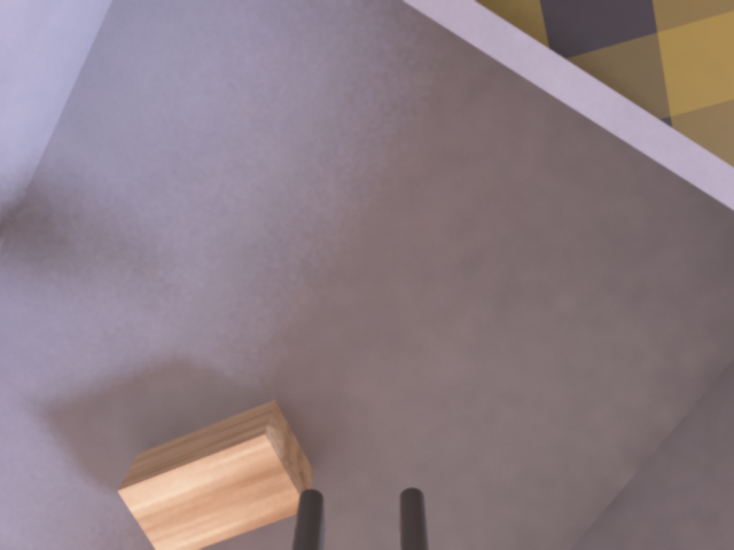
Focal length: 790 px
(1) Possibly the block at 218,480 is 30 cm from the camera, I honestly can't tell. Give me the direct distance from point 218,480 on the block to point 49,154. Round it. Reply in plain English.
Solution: Around 10 cm, point to point.
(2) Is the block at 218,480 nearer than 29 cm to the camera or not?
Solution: Yes.
